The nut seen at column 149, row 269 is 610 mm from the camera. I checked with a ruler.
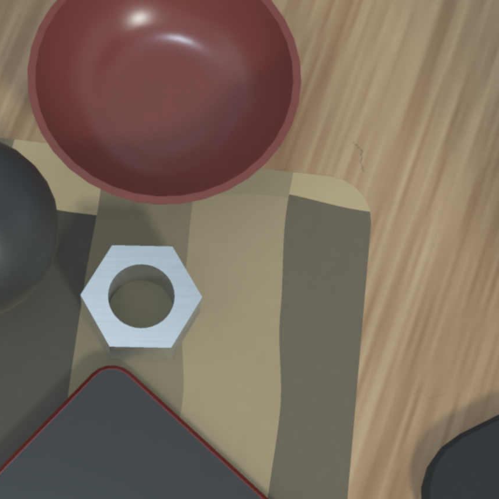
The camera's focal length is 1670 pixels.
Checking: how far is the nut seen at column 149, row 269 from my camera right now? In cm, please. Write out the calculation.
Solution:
Distance = 61.0 cm (your figure)
There's nothing to calculate: the depth is 61.0 cm.
